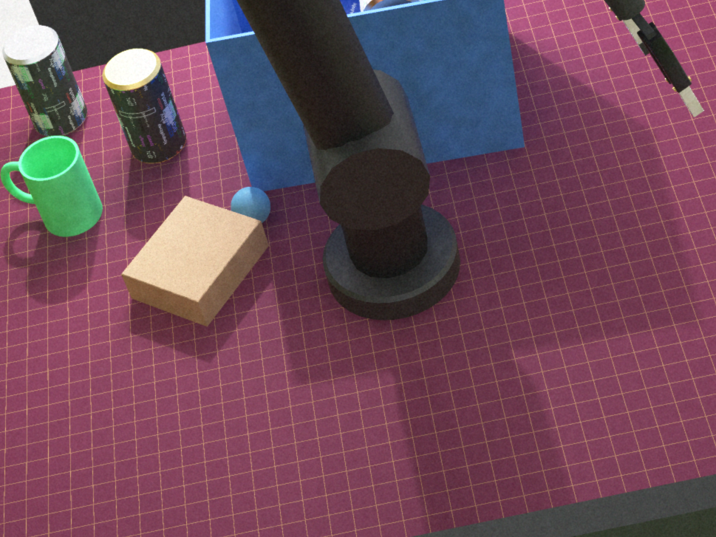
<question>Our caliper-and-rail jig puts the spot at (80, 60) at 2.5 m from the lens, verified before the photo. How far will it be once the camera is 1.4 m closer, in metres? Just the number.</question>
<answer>1.1</answer>
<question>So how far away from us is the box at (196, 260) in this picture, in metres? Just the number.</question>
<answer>1.75</answer>
